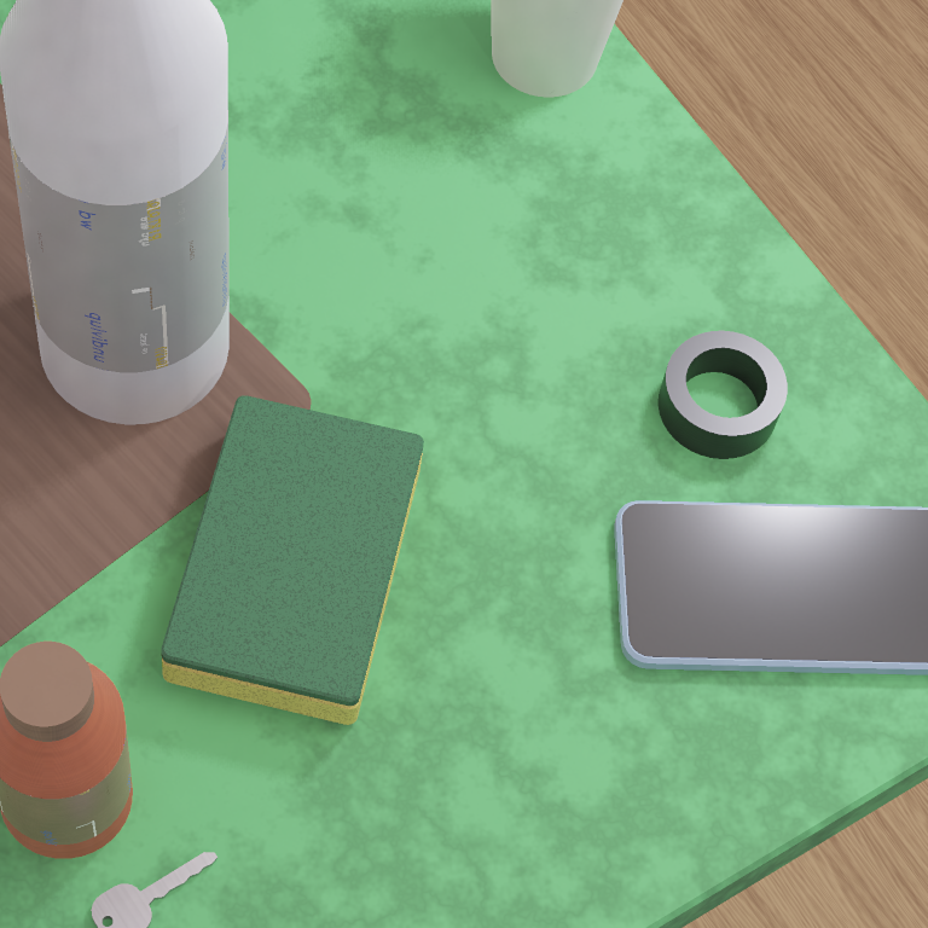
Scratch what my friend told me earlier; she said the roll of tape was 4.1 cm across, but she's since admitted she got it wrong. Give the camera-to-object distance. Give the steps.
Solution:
True span ≈ 4.7 cm
Edges: (665, 376), (779, 414)
Span in the image = sqrt((779 - 665)^2 + (414 - 376)^2) = 120 px
Focal length ≈ 2320 px
Depth = focal length * true span / span in the image = 2320 * 4.7 / 120 = 90.9 cm
